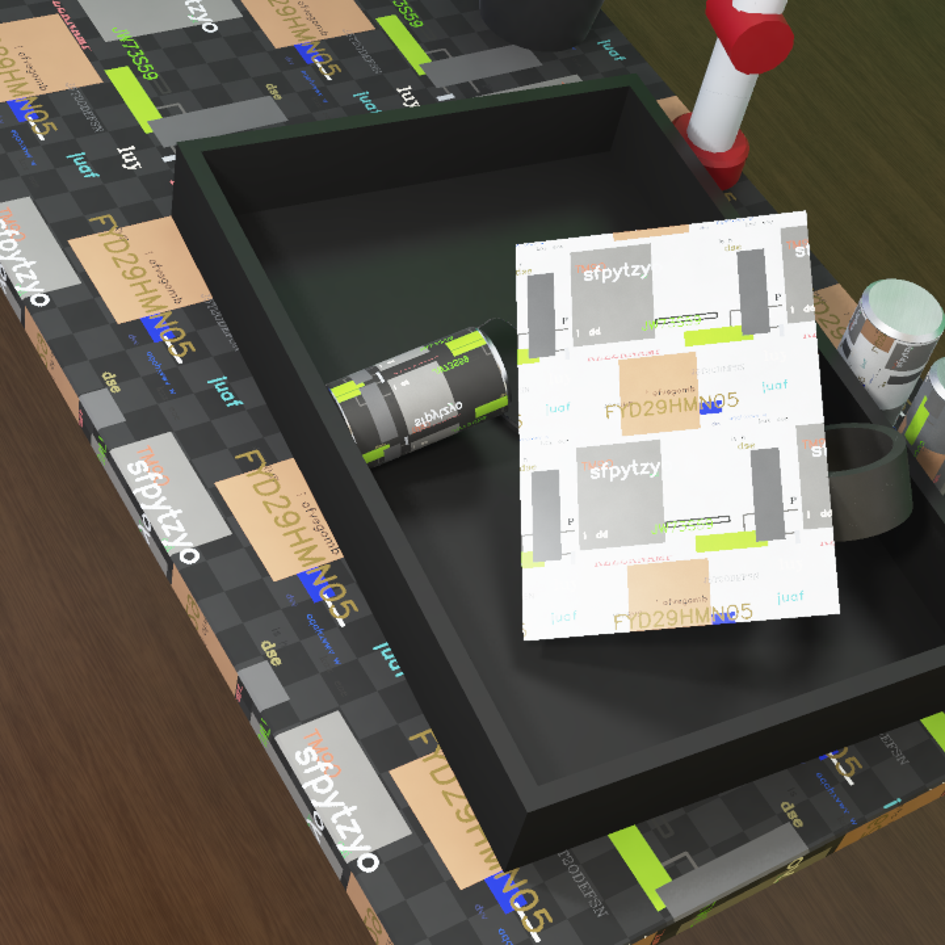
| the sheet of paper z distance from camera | 1.28 meters. |
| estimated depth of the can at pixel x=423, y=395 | 1.29 meters. |
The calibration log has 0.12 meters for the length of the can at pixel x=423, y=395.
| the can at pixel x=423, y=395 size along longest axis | 0.12 meters. |
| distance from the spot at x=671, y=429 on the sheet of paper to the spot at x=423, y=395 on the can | 0.18 meters. |
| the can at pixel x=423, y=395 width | 0.07 meters. |
